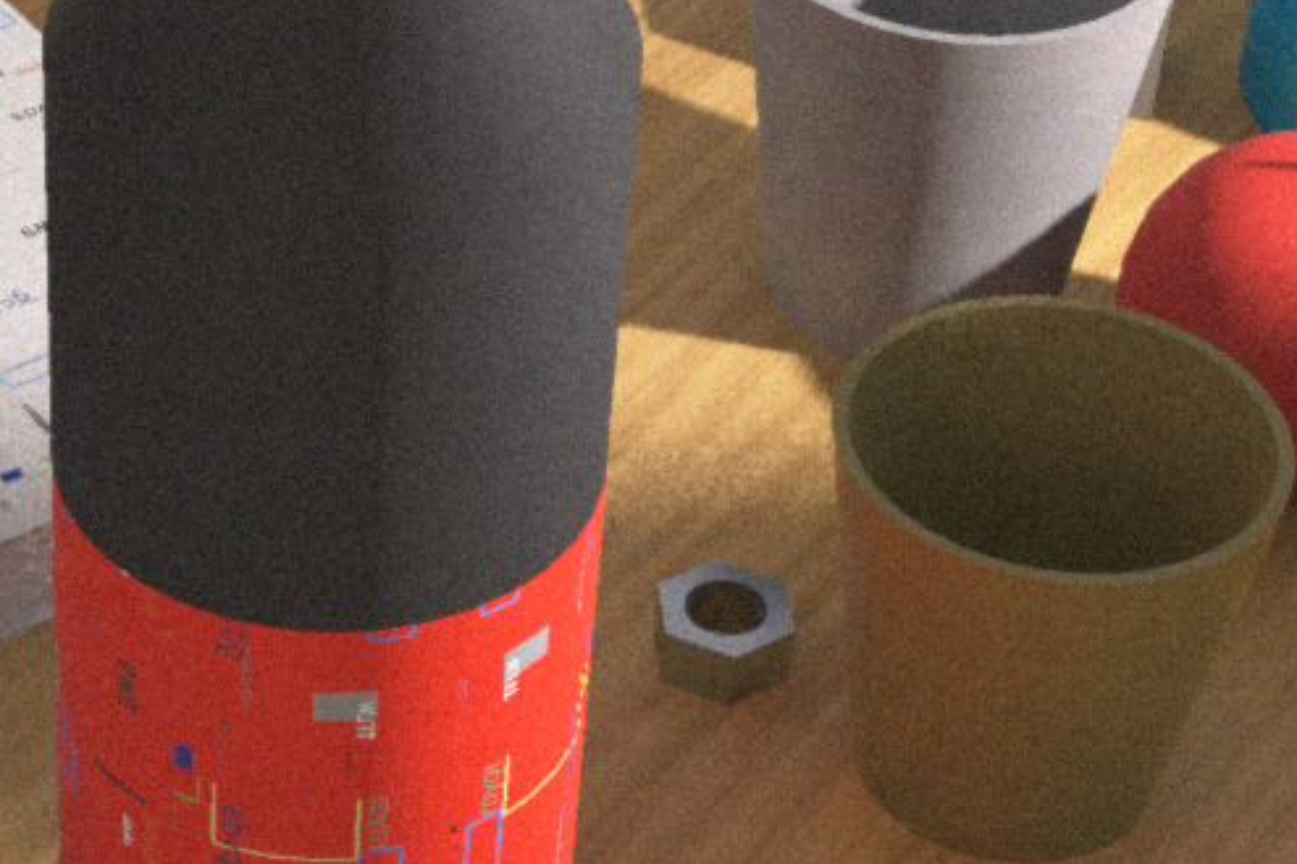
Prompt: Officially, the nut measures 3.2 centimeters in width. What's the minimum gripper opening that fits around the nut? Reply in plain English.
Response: I'll go with the given 3.2 centimeters.

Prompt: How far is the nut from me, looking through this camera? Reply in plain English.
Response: That's 99.3 centimeters.

